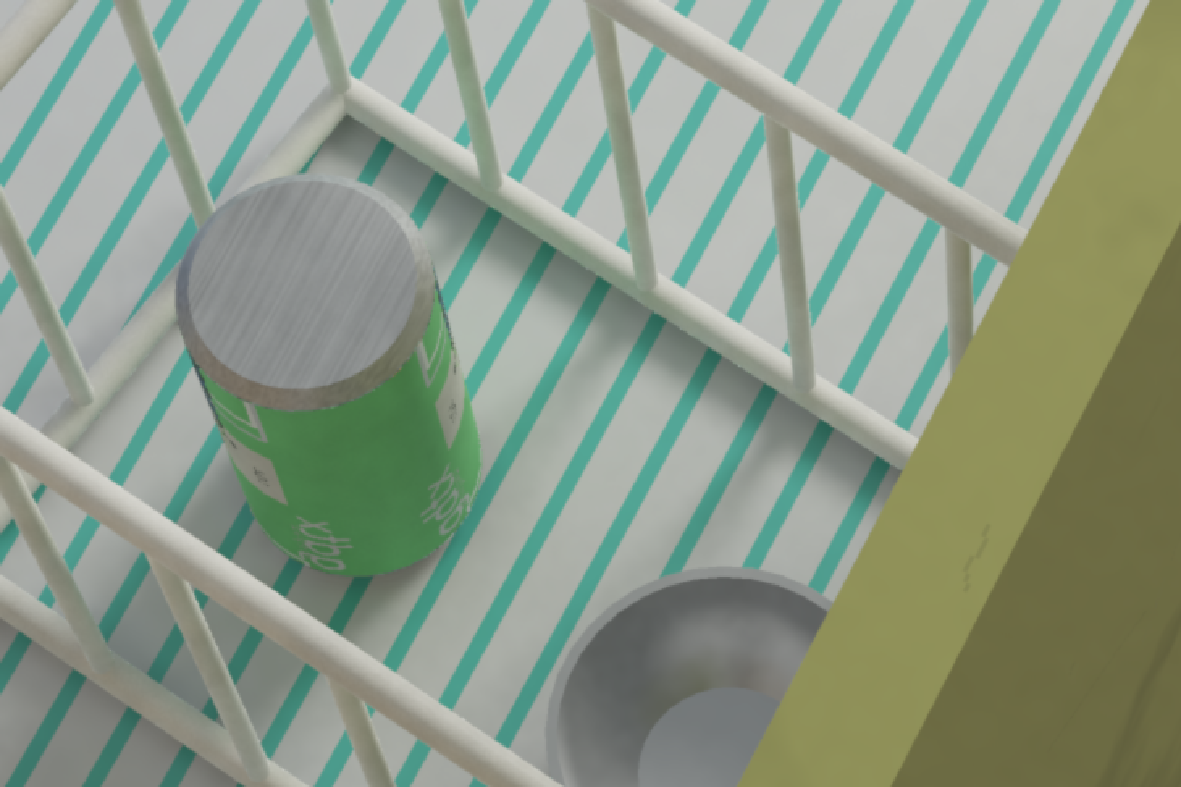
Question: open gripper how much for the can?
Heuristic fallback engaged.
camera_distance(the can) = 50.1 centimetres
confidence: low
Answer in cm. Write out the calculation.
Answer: Distance from the camera ≈ 122.4 cm
Endpoints: (213, 415), (451, 336)
Apparent span = √((451 - 213)² + (415 - 336)²) = 251 px
Focal length ≈ 4780 px
Physical span = distance from the camera × apparent span / focal length = 122.4 × 251 / 4780 = 6.4 cm
